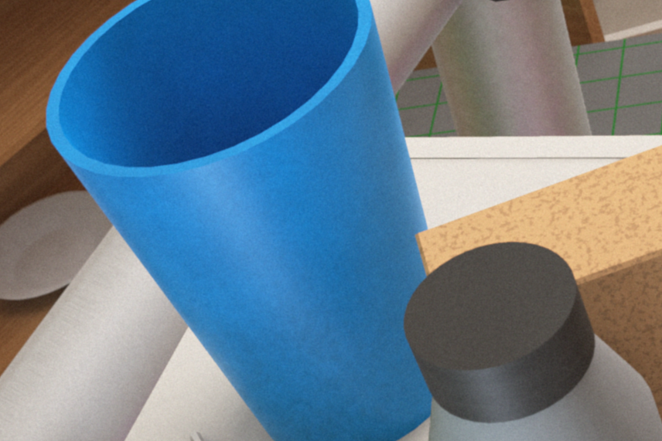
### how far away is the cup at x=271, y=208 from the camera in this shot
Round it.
39 cm.

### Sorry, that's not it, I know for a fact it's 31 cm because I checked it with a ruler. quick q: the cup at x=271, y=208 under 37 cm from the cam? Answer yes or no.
Yes.

